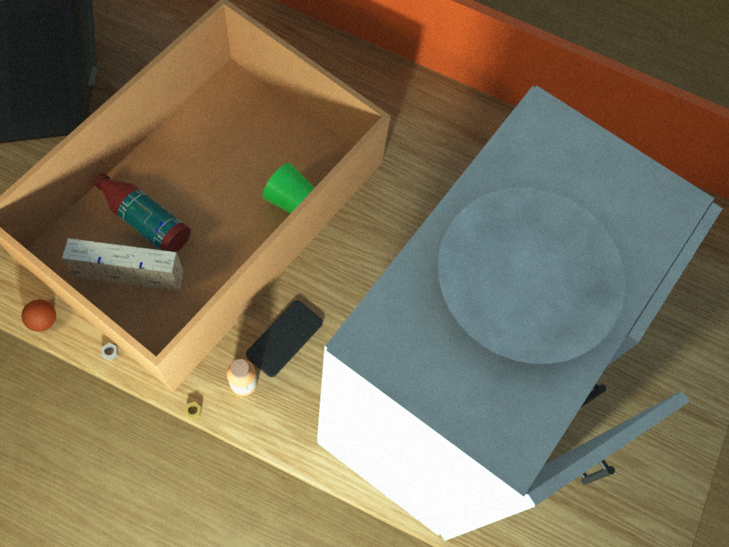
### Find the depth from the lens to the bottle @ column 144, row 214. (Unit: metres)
1.458 m.

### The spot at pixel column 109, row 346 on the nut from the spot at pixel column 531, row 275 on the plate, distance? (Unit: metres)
About 0.831 m apart.

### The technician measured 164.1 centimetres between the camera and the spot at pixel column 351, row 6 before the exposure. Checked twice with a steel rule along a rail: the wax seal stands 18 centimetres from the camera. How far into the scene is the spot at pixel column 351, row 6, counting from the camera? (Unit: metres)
From what you told me, 1.641 m.

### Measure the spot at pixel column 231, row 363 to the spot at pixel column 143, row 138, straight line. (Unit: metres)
0.516 m

